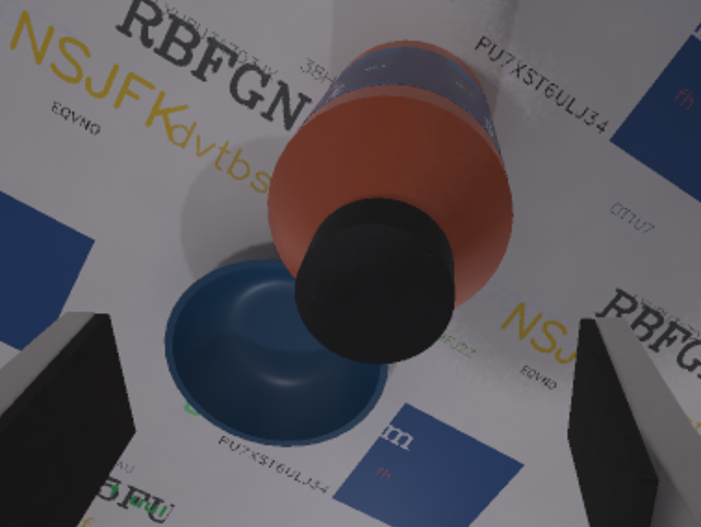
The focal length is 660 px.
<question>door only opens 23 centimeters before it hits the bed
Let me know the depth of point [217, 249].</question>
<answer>Approximately 26.9 centimeters</answer>
